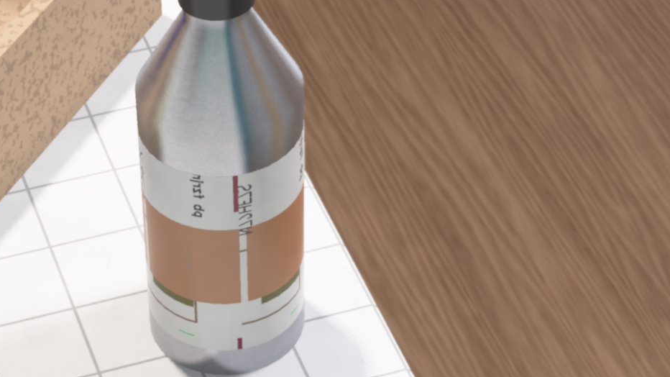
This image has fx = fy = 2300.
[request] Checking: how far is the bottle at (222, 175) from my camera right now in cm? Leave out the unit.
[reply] 89.4
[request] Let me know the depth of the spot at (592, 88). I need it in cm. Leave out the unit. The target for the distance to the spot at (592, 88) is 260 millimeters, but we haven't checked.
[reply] 248.3
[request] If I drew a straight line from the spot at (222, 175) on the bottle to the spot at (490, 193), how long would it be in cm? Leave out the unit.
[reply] 147.5
